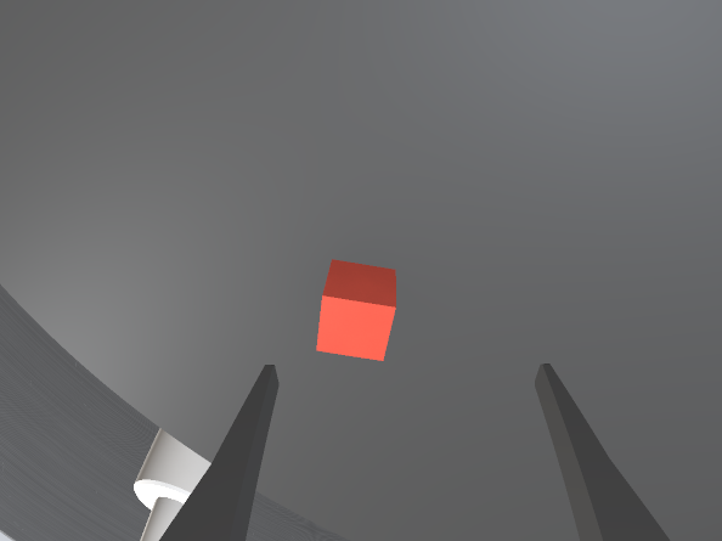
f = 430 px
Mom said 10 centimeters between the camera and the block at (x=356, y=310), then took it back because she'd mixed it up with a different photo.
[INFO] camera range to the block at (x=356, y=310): 19 centimeters
